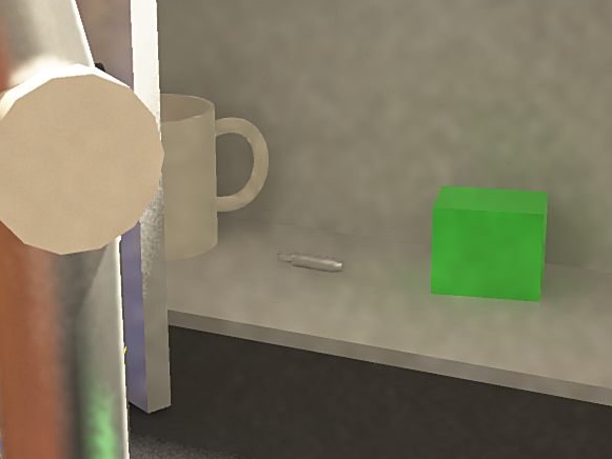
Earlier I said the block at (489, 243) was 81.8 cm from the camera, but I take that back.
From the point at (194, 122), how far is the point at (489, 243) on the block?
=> 19.9 cm
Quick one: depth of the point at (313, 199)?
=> 98.5 cm
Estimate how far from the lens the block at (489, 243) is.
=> 86.1 cm
